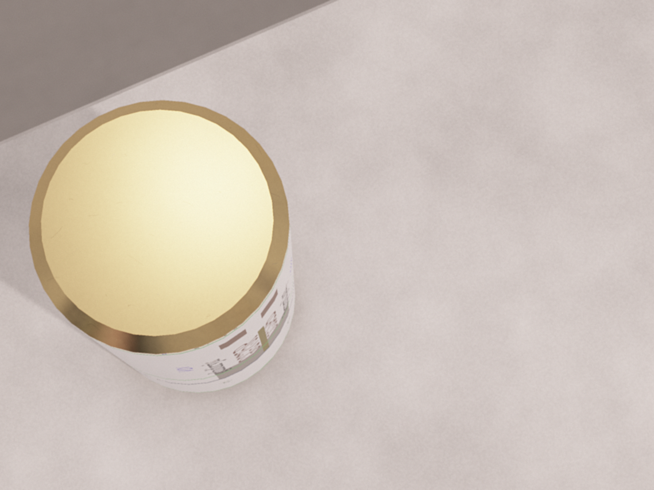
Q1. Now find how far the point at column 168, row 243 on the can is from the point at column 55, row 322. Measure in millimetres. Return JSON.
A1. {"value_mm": 133}

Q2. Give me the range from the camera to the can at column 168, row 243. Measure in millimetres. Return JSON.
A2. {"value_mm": 294}

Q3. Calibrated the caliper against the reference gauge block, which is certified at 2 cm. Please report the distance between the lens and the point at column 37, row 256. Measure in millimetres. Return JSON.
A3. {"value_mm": 296}

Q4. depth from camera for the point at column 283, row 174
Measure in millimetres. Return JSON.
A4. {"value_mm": 425}

